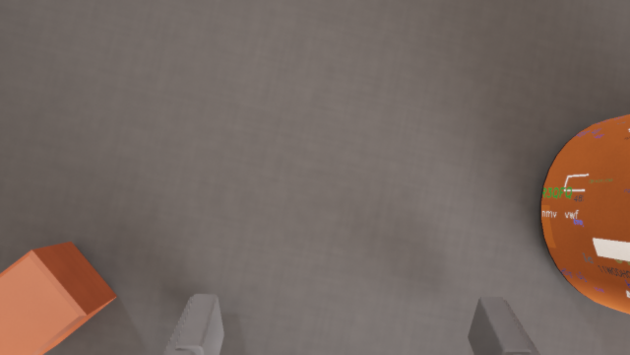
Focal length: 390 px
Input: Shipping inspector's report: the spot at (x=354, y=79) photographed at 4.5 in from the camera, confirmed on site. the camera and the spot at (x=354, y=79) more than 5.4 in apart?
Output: No.
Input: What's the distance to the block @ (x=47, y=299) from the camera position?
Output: 3.4 in.
